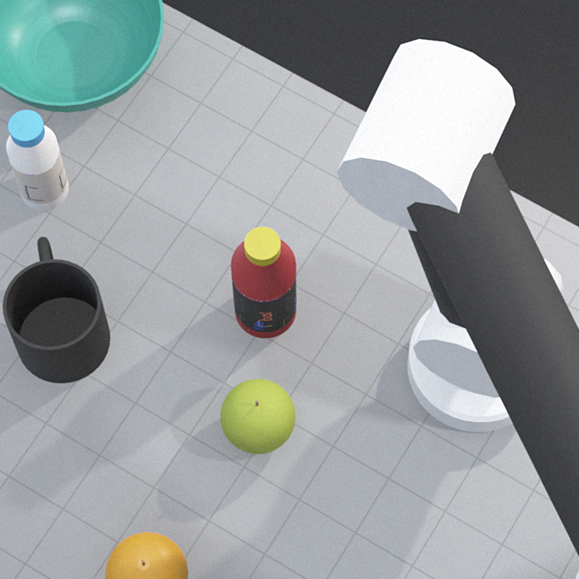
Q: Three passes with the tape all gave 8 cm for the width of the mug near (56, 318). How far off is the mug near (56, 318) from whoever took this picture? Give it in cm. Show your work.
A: Real span ≈ 8.0 cm, as given
Endpoints: (8, 329), (99, 292)
Apparent span = √((99 − 8)² + (329 − 292)²) = 98 px
Focal length ≈ 1830 px
Depth = focal length × real span / apparent span = 1830 × 8.0 / 98 = 149.4 cm
